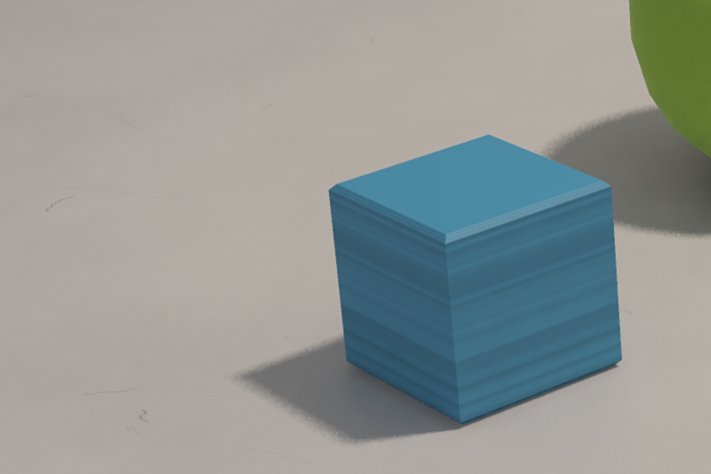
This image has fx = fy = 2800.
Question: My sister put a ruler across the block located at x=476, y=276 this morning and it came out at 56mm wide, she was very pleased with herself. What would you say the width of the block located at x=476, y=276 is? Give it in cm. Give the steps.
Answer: Physical span = 5.6 cm (as stated)
No estimate is needed, so the answer is 5.6 cm.
